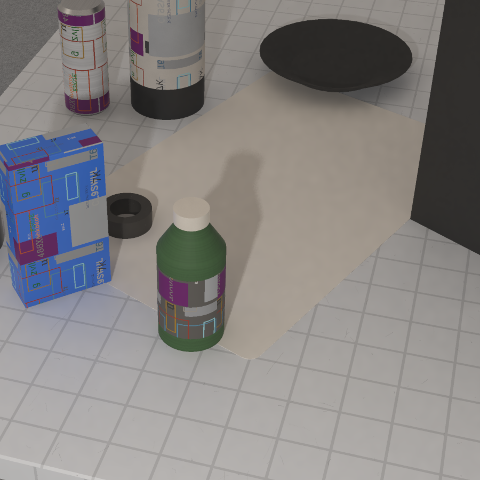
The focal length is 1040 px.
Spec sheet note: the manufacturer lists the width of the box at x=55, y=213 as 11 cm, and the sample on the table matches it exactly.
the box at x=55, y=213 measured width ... 11 cm.
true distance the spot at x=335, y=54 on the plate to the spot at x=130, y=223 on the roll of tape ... 54 cm.
